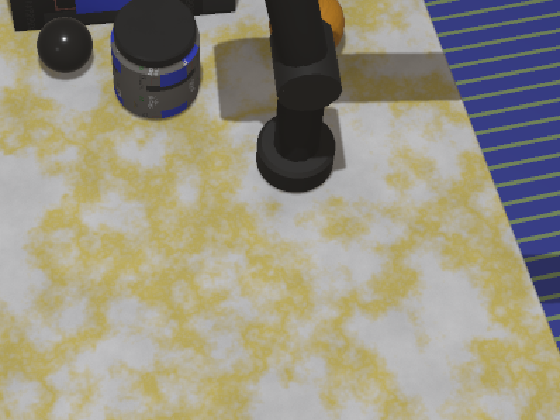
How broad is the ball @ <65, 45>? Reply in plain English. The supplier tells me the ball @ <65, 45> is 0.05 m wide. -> 0.05 m wide.
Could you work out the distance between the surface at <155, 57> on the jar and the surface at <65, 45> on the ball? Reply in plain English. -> I get 0.11 m.
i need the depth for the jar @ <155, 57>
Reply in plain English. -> The depth is 1.28 m.
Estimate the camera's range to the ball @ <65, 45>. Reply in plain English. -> That's 1.34 m.
